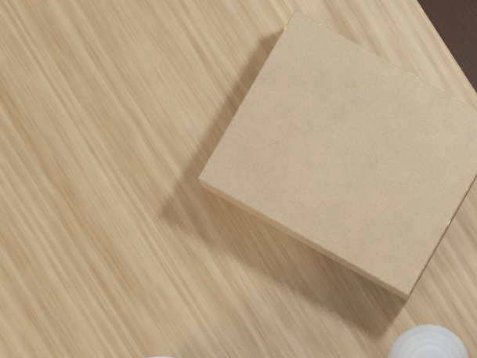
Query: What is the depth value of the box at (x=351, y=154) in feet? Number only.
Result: 4
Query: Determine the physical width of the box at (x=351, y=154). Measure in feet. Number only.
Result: 0.5
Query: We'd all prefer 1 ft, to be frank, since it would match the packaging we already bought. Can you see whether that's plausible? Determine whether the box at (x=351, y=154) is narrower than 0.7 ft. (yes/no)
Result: Yes.
